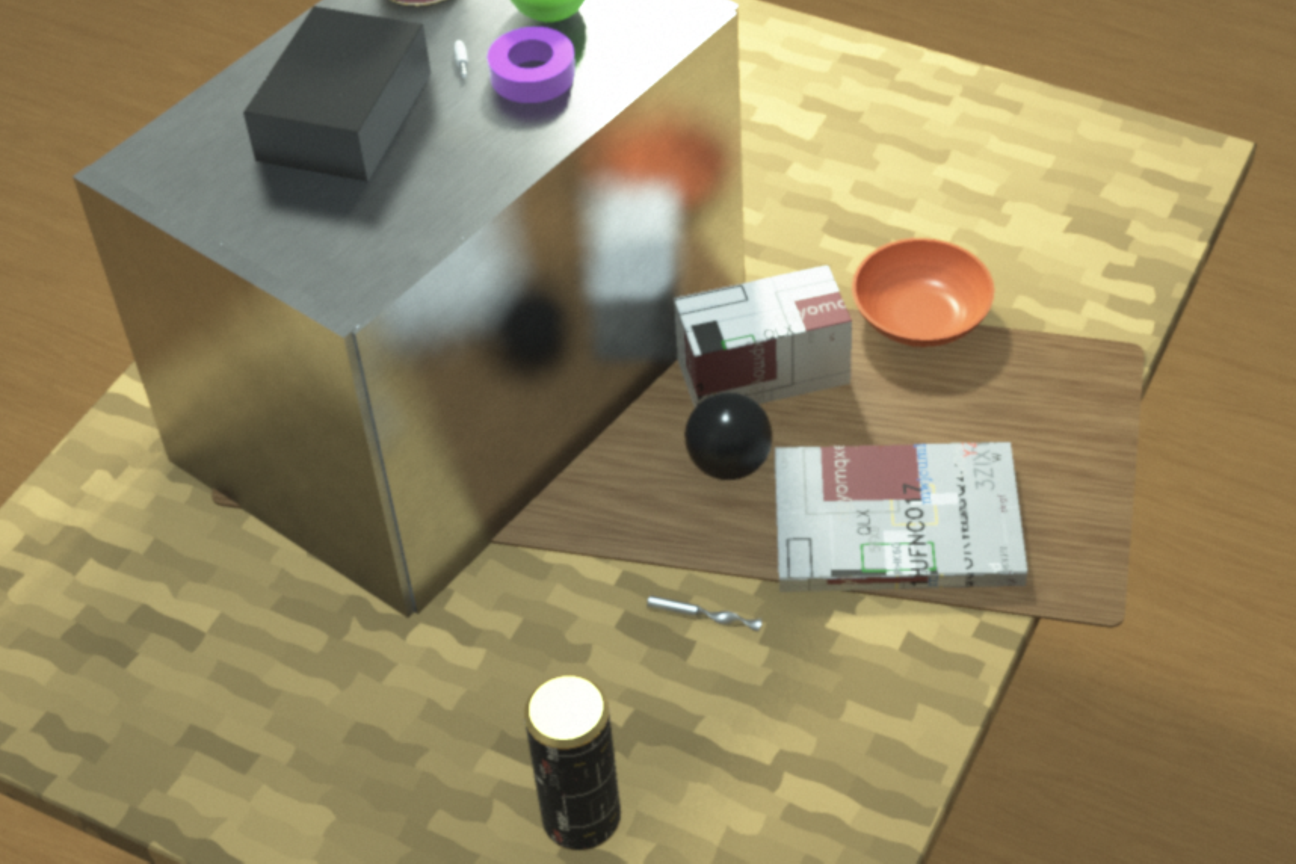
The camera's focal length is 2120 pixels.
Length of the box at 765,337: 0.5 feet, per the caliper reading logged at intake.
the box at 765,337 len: 0.5 feet
